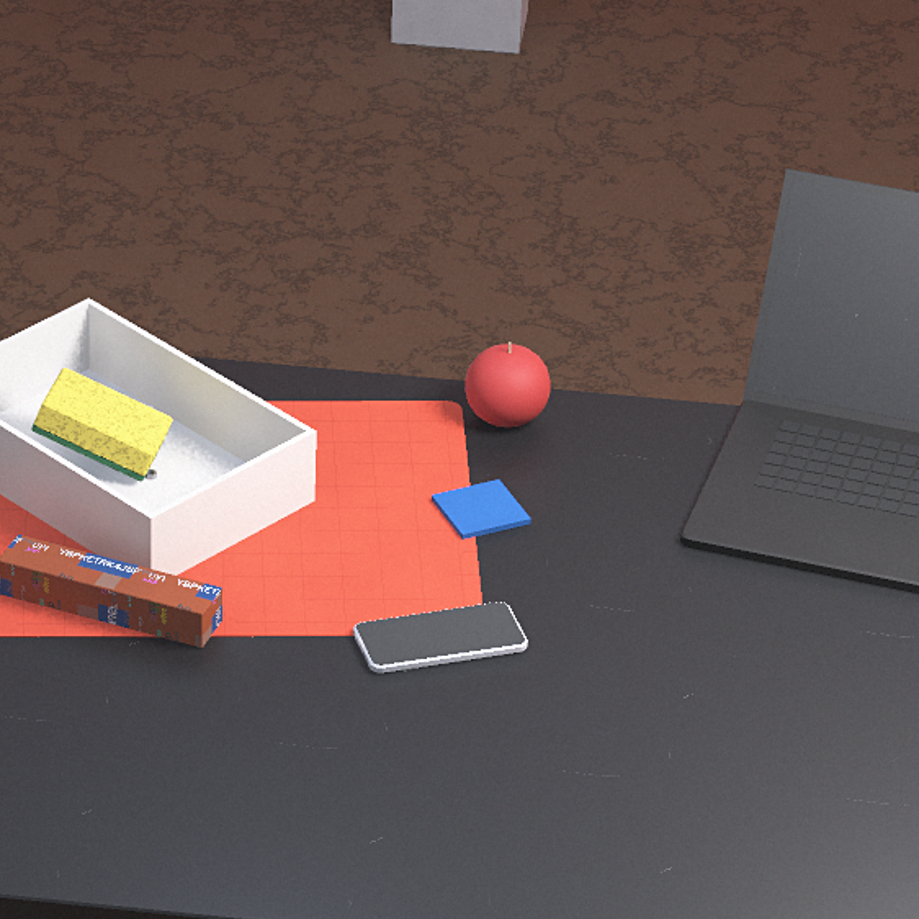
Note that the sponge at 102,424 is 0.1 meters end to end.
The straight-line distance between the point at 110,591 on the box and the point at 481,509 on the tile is 0.3 meters.
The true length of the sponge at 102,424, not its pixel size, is 0.1 meters.
